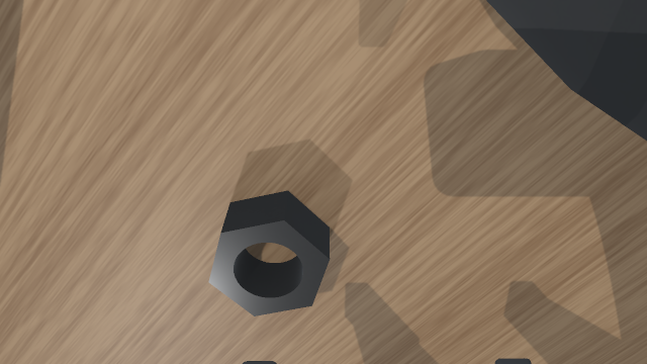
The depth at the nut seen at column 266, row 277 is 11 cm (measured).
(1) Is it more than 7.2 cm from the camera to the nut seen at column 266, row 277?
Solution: yep
